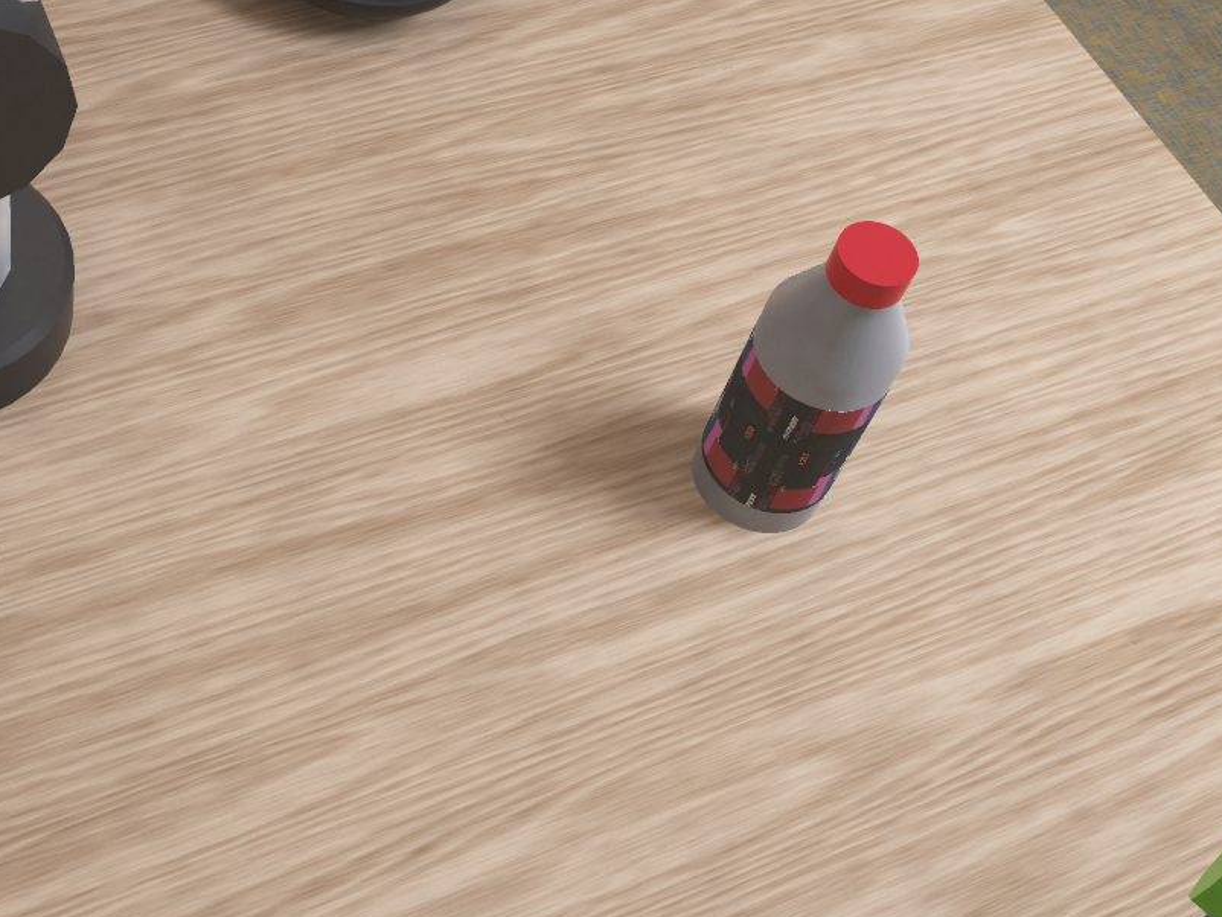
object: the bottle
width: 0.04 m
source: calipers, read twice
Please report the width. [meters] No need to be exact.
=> 0.04 m
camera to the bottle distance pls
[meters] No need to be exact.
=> 0.56 m
